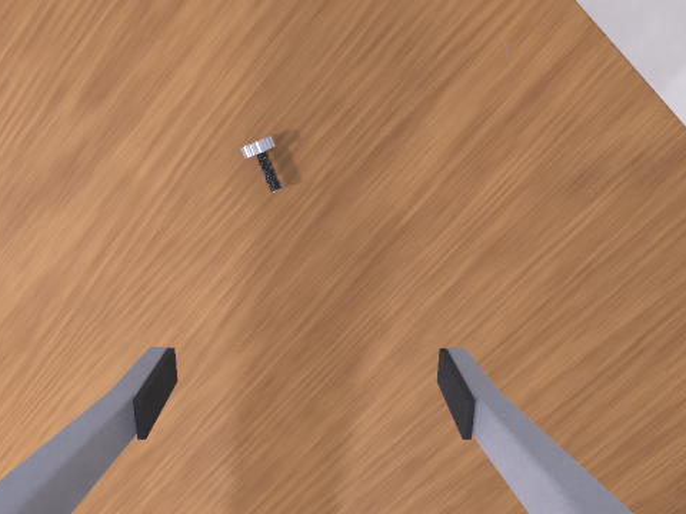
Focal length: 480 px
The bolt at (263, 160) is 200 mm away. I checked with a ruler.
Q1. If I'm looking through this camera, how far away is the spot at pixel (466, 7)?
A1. Around 197 mm.

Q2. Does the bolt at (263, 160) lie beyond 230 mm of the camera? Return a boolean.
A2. False

